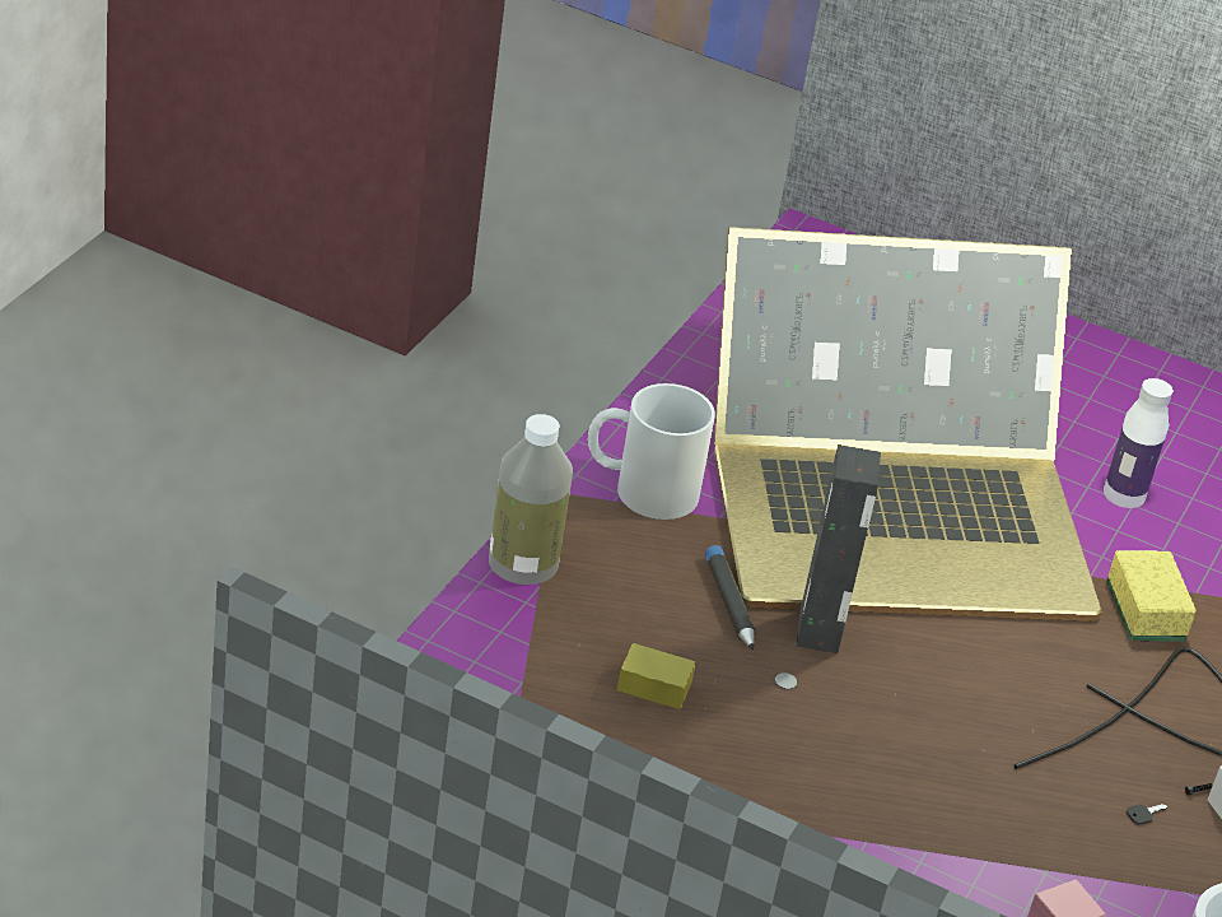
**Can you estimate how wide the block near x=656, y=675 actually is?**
~0.06 meters.

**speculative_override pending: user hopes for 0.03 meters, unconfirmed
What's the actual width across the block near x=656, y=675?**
~0.06 meters.

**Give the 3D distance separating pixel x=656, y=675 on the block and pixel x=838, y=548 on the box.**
~0.2 meters.

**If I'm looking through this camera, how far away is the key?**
~2.42 meters.

